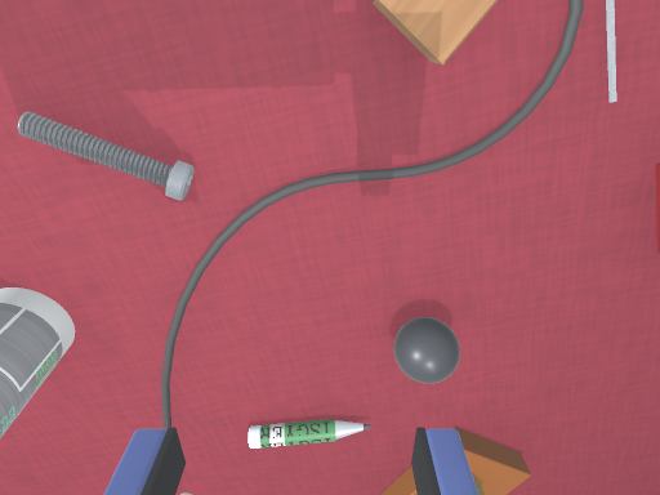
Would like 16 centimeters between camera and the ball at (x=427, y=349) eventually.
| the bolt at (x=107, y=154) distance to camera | 18.5 centimeters |
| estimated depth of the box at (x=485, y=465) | 30.4 centimeters |
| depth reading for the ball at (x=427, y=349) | 22.6 centimeters |
